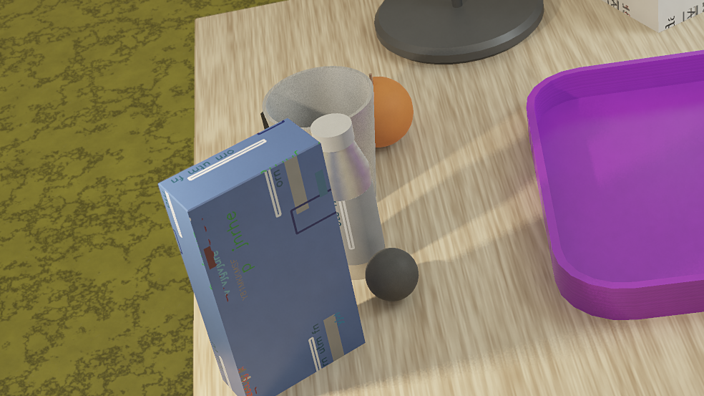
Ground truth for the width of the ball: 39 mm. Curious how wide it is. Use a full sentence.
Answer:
In reality, the ball is 39 mm wide.
